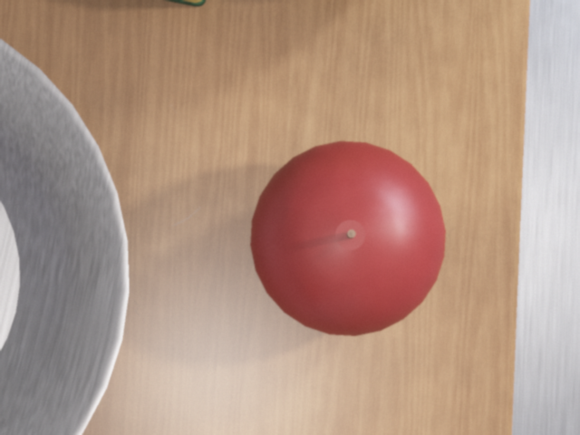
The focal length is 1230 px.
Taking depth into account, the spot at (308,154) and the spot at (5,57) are 116 millimeters apart.
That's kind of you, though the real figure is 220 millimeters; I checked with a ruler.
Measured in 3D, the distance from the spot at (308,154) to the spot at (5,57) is 220 millimeters.
